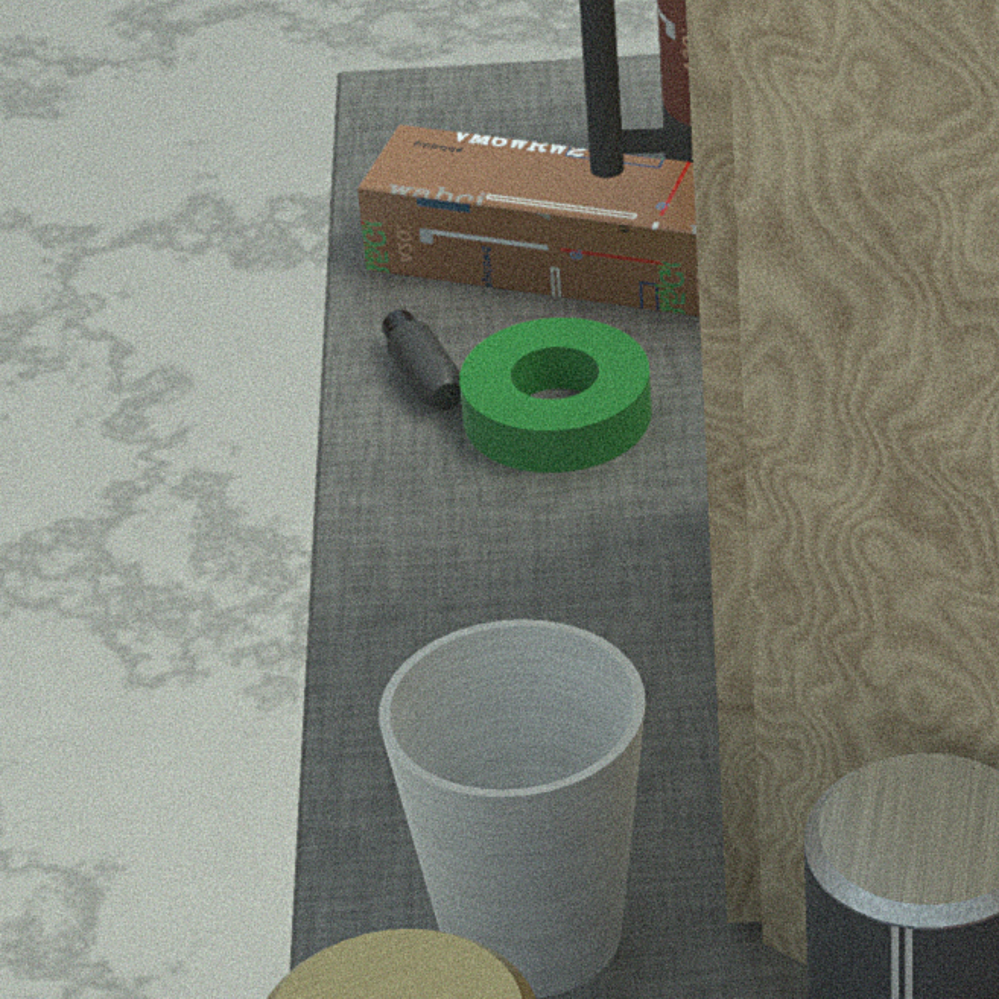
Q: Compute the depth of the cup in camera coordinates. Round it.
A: Looks like 1.03 m.
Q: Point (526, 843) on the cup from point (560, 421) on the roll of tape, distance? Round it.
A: I get 0.27 m.
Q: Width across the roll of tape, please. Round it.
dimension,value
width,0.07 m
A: The answer is 0.07 m.
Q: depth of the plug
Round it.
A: 1.37 m.
